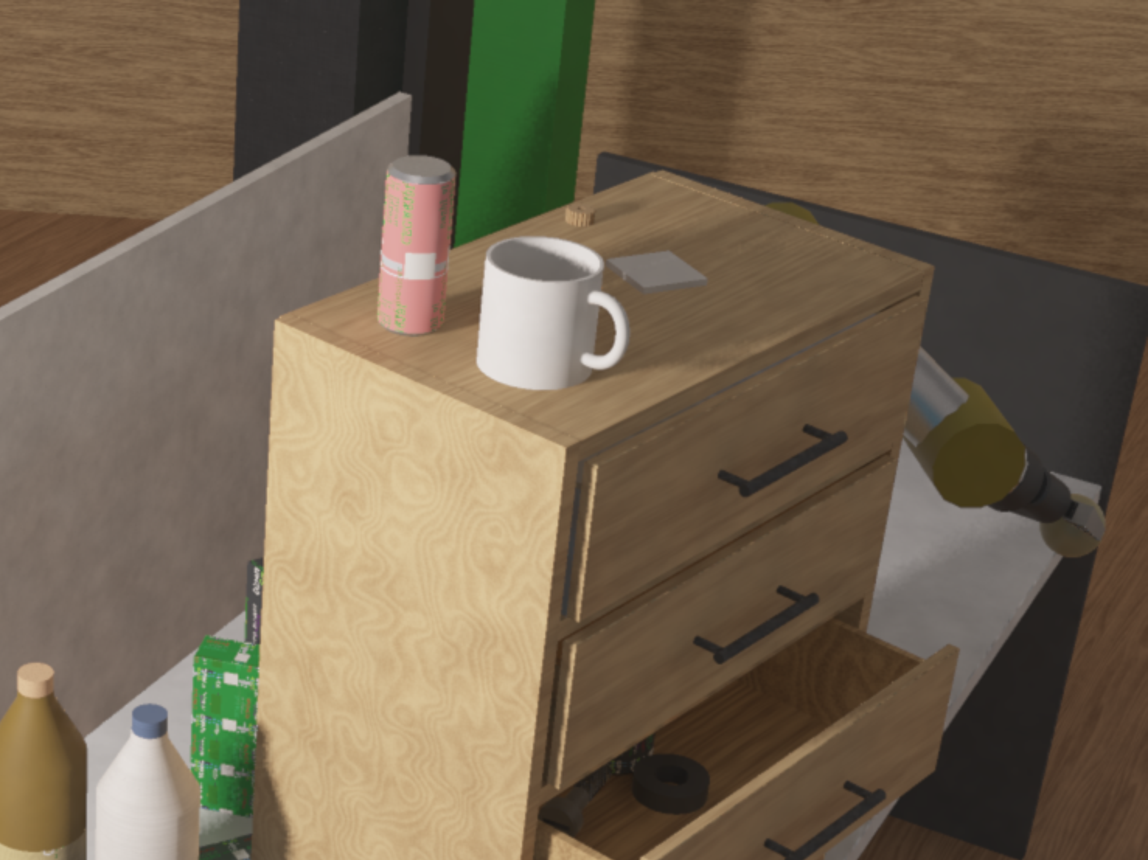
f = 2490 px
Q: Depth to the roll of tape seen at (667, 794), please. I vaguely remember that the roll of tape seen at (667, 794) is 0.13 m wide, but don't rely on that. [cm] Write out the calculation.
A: Actual size ≈ 6.8 cm
Edges: (632, 778), (707, 789)
Size in pixels = √((707 − 632)² + (789 − 778)²) = 76 px
Distance from the camera = focal length × actual size ÷ size in pixels = 2490 × 6.8 ÷ 76 = 222.8 cm
